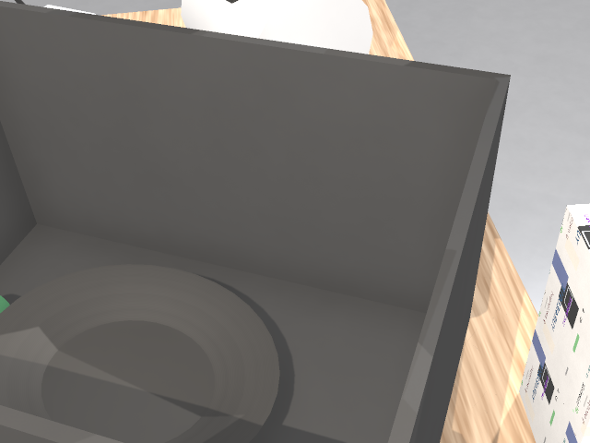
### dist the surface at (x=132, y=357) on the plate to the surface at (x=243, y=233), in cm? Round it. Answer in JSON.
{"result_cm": 13}

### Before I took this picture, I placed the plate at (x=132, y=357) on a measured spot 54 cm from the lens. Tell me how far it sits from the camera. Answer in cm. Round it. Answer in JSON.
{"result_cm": 54}

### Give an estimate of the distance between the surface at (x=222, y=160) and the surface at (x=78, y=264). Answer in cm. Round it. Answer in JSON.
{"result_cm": 18}

